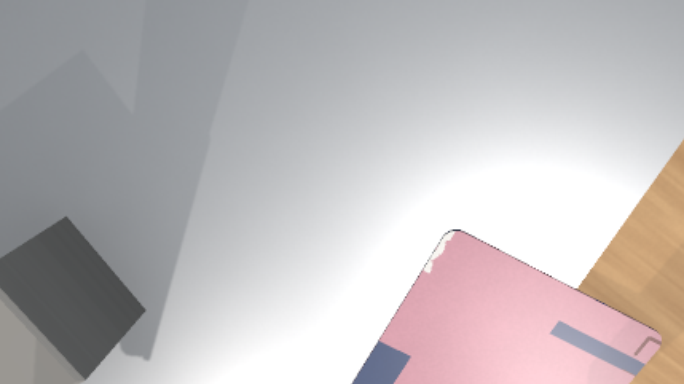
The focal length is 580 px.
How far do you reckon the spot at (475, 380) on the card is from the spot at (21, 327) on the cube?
The Euclidean distance from the spot at (475, 380) on the card to the spot at (21, 327) on the cube measures 92 mm.
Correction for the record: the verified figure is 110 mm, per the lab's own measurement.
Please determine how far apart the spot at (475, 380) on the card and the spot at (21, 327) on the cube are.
A string stretched from the spot at (475, 380) on the card to the spot at (21, 327) on the cube would measure 110 mm.
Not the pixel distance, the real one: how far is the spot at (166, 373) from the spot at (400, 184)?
A string stretched from the spot at (166, 373) to the spot at (400, 184) would measure 88 mm.
